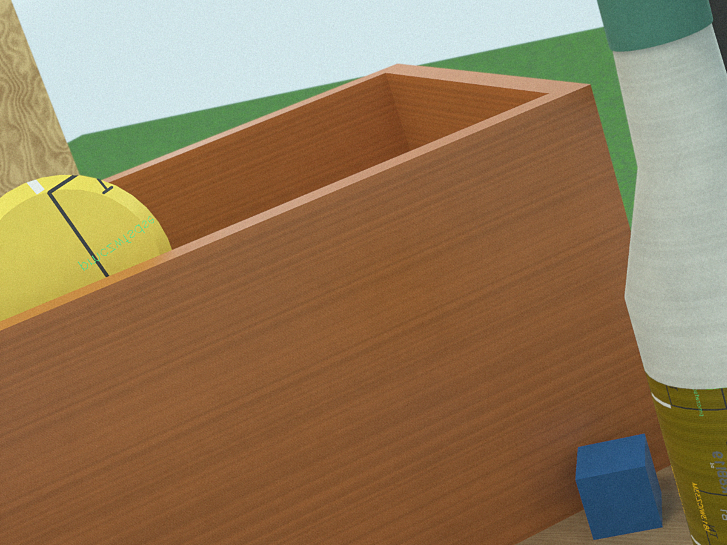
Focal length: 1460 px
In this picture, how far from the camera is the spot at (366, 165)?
75.6 cm
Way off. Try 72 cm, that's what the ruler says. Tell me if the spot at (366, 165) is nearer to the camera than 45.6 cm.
No
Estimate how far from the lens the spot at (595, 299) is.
57.2 cm
